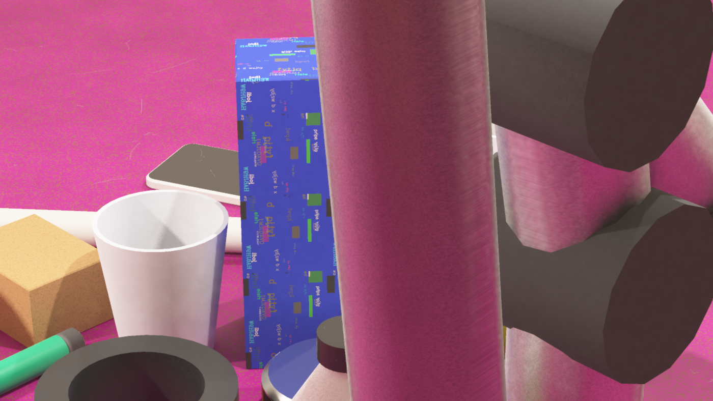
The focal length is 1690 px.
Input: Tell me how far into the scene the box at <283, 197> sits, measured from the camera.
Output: Roughly 99.7cm from the viewpoint.
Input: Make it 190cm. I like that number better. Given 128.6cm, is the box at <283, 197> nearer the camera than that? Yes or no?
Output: Yes
